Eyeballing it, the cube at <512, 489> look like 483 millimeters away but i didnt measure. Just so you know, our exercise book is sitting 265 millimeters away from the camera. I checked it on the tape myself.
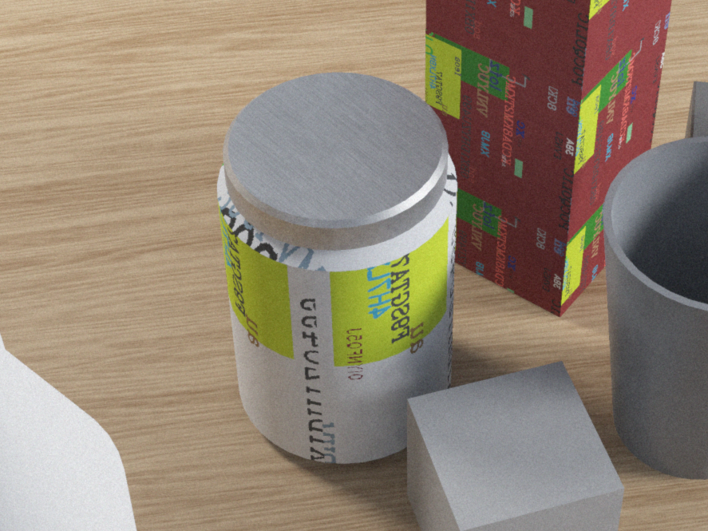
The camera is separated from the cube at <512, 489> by 609 millimeters.
